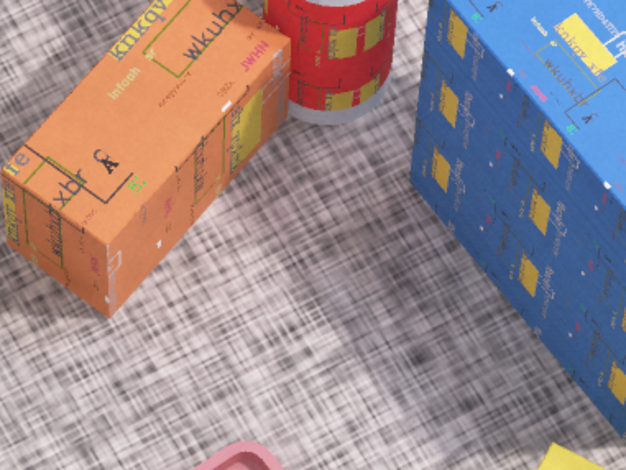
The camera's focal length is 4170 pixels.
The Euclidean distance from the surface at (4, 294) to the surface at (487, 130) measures 0.26 meters.
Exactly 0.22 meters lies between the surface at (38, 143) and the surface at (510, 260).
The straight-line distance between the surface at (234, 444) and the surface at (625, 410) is 0.18 meters.
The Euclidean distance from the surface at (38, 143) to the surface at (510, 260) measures 0.22 meters.
